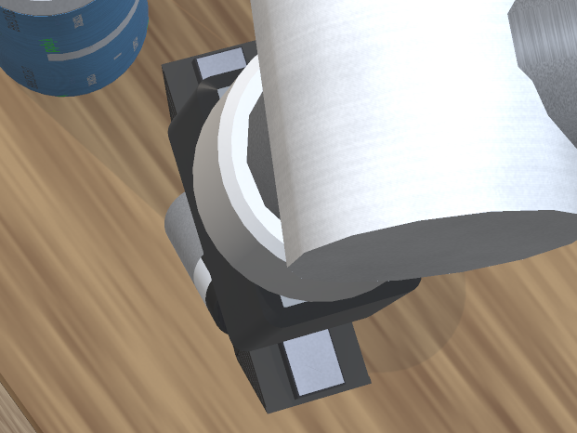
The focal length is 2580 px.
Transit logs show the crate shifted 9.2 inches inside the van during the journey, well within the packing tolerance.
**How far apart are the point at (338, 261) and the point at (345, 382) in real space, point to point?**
7 inches.

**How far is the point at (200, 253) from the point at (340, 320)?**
3.9 inches.

